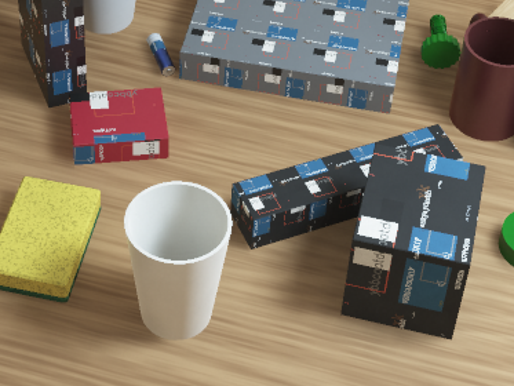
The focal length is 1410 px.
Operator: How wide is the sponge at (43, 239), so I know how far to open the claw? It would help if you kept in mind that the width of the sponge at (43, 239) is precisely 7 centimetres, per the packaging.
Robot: 7 centimetres.
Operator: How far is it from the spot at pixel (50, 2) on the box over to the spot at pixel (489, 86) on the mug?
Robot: Around 38 centimetres.
